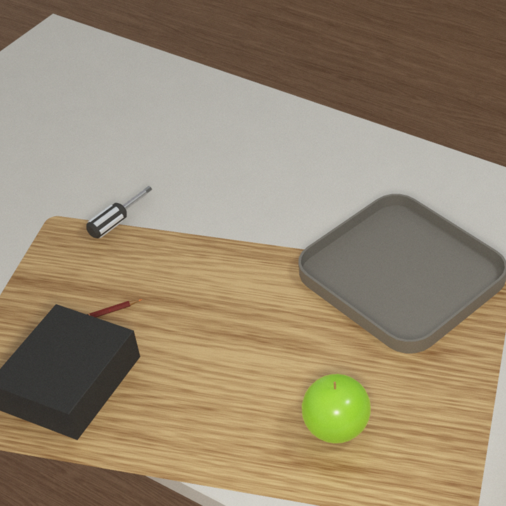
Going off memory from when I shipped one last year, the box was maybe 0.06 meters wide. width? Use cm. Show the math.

Depth: about 123.8 cm
Opposite edges: (25, 339), (106, 400)
Apparent size = sqrt((106 - 25)^2 + (400 - 339)^2) = 101 px
Focal length: about 1100 px
Real size = depth * apparent size / focal length = 123.8 * 101 / 1100 = 11.4 cm
